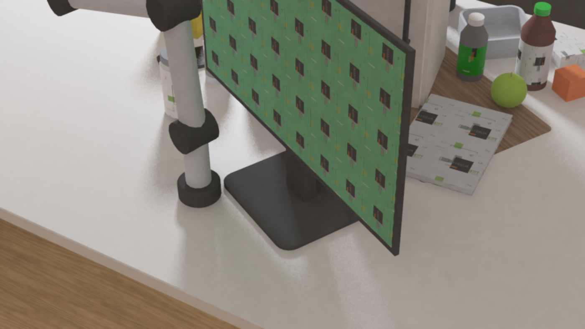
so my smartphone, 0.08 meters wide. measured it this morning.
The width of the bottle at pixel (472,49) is 0.05 meters.
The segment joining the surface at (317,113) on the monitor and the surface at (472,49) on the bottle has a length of 0.54 meters.
